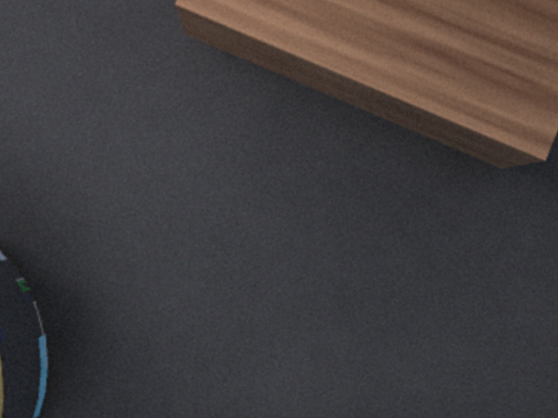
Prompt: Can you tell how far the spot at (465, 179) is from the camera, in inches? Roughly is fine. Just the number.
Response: 6

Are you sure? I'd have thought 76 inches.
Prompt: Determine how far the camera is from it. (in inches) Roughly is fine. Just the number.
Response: 6

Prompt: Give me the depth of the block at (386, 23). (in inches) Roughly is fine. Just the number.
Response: 5

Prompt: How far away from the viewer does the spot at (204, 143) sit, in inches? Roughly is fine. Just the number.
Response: 6

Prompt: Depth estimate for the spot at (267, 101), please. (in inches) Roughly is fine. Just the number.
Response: 6

